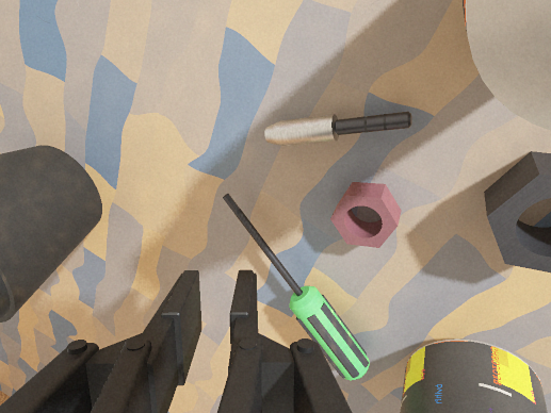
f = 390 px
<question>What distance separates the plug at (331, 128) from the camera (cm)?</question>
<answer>Roughly 15.8 centimetres.</answer>
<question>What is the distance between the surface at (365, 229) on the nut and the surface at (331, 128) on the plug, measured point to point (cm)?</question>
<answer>I'd say 5.2 centimetres.</answer>
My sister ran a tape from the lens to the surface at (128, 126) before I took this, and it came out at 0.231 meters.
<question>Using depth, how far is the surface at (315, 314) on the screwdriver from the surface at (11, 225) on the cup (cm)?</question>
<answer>I get 17.4 centimetres.</answer>
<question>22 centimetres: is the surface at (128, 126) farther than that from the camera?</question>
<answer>yes</answer>
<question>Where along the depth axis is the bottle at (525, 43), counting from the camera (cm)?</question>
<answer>That's 5.9 centimetres.</answer>
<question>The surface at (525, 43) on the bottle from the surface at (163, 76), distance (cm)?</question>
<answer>18 centimetres</answer>
